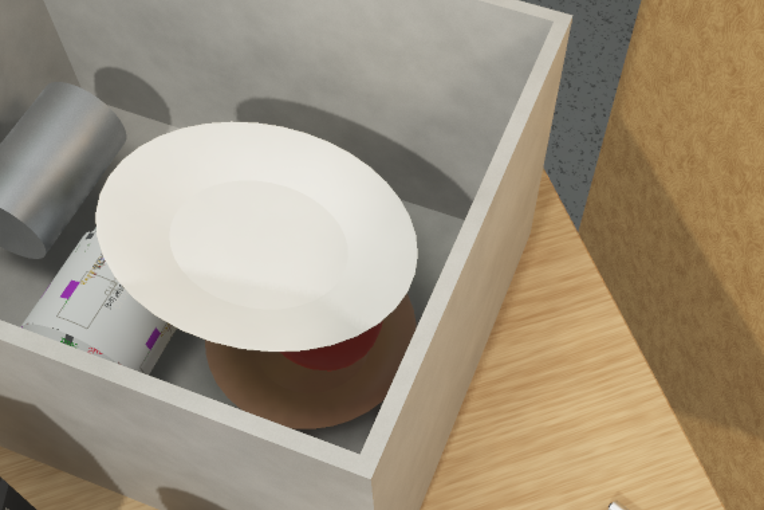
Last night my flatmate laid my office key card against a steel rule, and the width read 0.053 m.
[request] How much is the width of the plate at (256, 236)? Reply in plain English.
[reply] 0.187 m wide.
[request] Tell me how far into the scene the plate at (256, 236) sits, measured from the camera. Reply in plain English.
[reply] The depth is 0.565 m.
